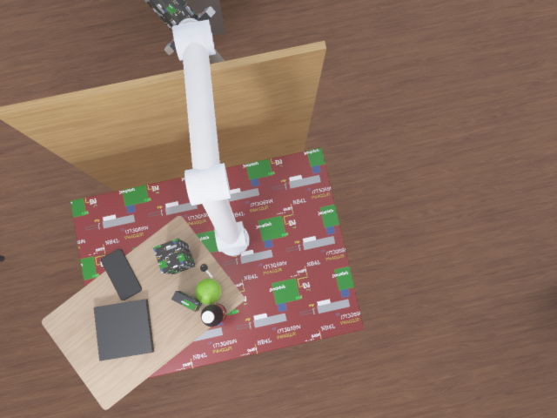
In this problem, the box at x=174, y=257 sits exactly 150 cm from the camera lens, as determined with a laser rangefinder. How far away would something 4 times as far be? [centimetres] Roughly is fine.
600 cm
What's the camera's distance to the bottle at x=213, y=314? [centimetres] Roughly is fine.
144 cm
